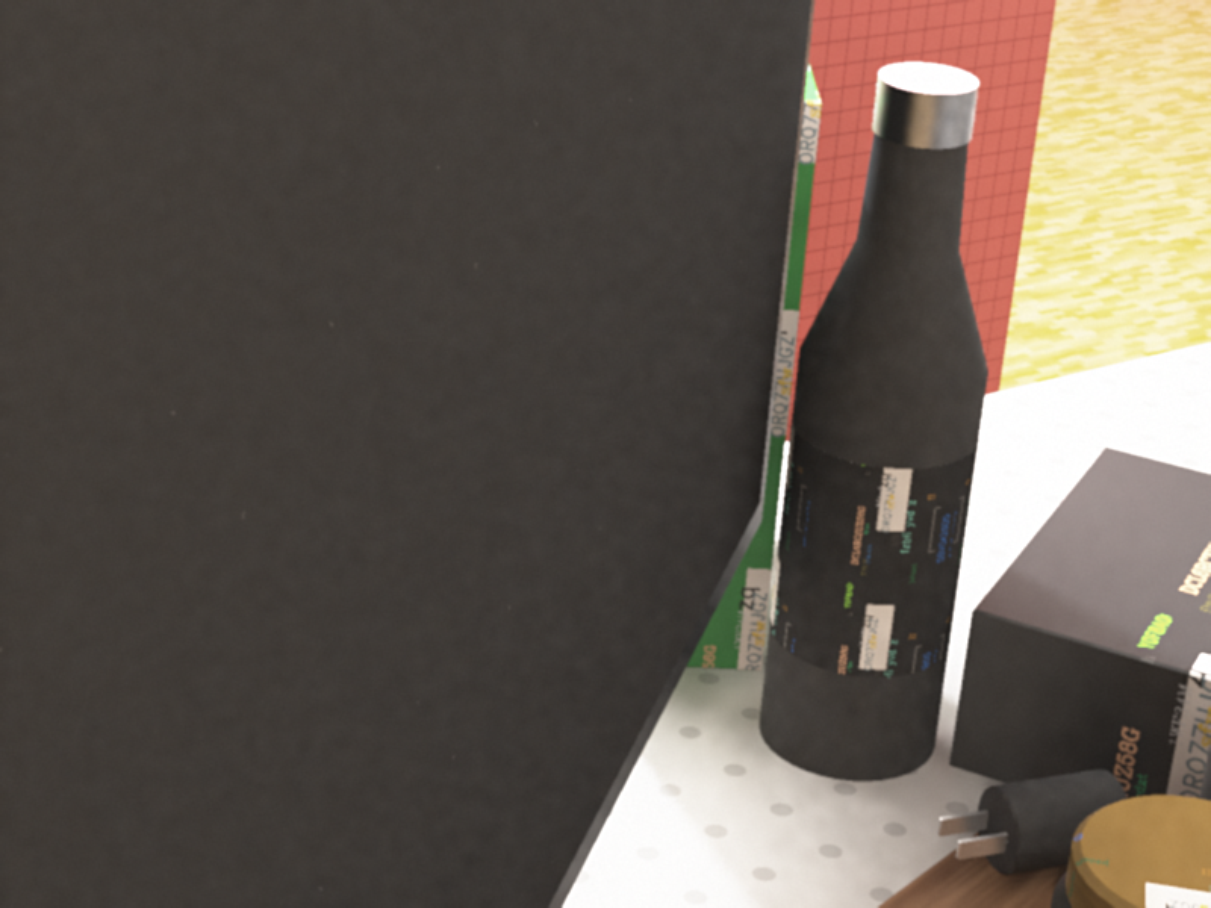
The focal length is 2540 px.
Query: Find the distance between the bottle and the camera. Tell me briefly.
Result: 30.9 inches or so.
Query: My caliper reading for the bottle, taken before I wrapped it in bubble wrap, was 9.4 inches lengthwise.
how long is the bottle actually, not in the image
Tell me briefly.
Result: It's 9.4 inches long.
